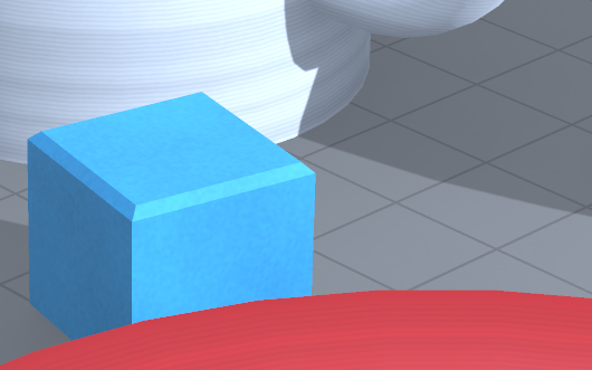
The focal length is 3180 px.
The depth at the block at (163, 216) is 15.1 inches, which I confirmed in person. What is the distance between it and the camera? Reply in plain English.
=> Relative to the camera, the block at (163, 216) sits at a depth of 15.1 inches.
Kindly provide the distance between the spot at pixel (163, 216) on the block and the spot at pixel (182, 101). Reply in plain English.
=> The vector from the spot at pixel (163, 216) on the block to the spot at pixel (182, 101) has a length of 1.2 inches.
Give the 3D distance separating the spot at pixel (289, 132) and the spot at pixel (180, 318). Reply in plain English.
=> A string stretched from the spot at pixel (289, 132) to the spot at pixel (180, 318) would measure 3.3 inches.
